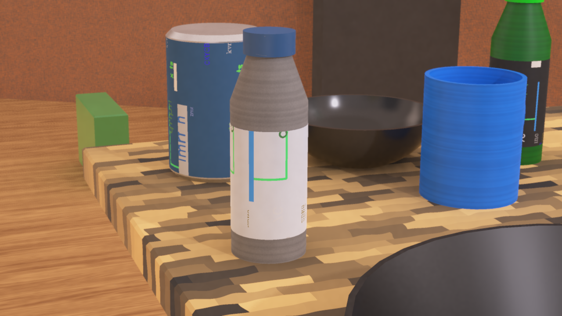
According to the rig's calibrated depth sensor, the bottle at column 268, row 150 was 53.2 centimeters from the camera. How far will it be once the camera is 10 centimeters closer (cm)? 43.2 centimeters
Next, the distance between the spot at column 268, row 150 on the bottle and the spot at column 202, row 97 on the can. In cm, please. 16.2 centimeters
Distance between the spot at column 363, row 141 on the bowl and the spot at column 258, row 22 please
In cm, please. 282.3 centimeters
